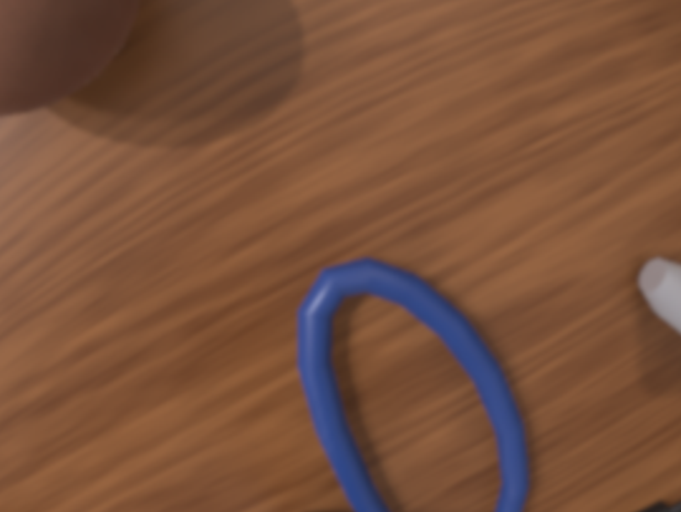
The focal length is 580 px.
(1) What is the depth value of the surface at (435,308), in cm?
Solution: ~10.9 centimetres
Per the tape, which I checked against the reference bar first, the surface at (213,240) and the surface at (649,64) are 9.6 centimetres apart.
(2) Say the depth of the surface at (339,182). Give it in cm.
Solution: ~10.4 centimetres
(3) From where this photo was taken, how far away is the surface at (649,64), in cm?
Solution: ~10.8 centimetres
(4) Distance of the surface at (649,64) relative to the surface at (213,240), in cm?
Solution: 9.6 centimetres
